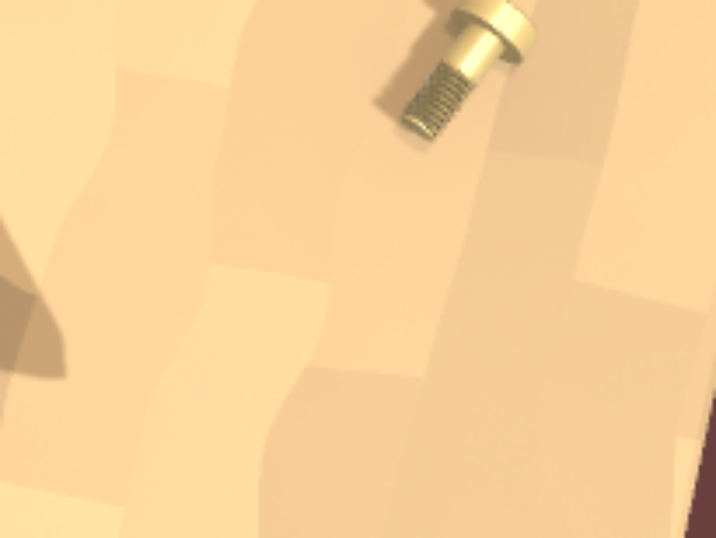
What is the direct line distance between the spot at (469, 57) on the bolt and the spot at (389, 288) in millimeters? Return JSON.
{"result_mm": 43}
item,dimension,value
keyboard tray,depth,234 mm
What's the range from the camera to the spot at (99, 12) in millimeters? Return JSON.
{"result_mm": 237}
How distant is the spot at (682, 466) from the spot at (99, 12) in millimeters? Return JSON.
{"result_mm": 131}
